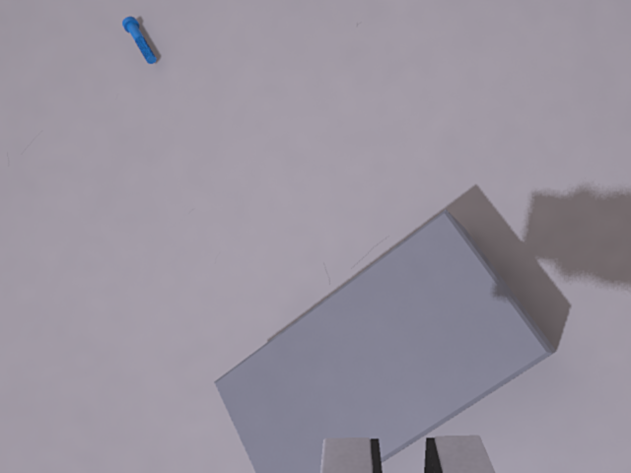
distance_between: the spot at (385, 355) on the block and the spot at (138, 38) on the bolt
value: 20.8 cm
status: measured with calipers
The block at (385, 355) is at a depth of 16.6 cm.
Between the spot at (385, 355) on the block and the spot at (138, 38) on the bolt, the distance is 20.8 cm.
